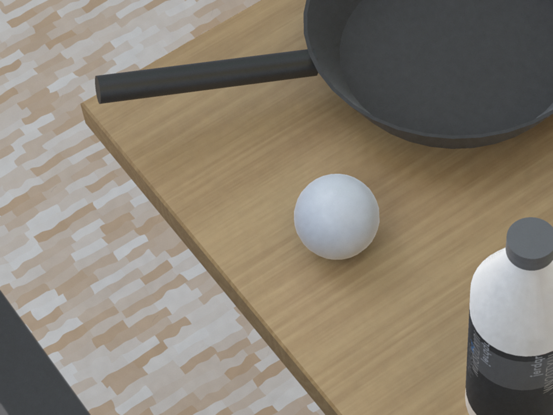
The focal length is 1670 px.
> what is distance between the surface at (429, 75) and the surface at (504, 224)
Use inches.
That's roughly 5.9 inches.
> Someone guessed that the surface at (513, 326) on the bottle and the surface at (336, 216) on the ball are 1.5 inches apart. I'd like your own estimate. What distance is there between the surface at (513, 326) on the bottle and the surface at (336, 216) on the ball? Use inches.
Close to 8.1 inches.
